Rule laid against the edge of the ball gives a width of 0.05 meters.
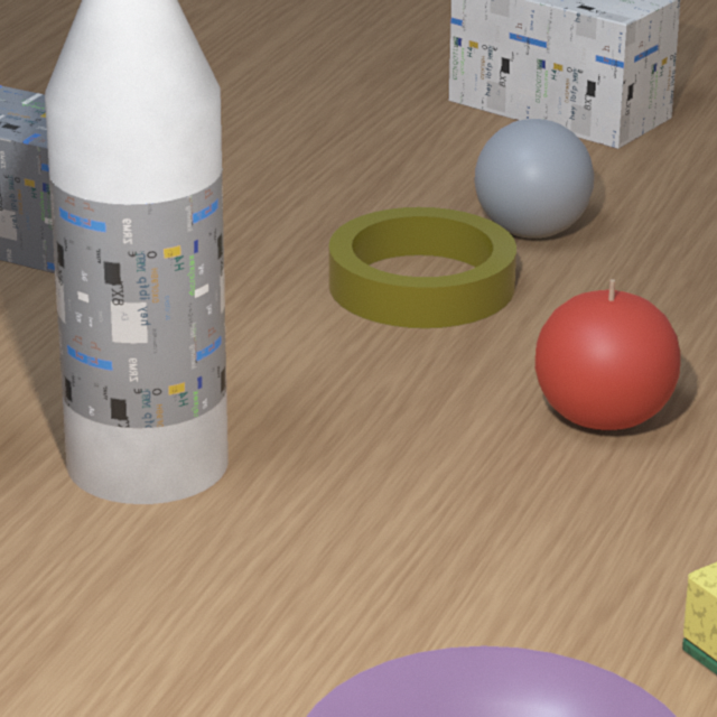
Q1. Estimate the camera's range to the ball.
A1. Approximately 0.98 meters

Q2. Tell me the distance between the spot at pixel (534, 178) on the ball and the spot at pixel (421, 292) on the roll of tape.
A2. Approximately 0.09 meters

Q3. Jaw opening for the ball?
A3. 0.05 meters

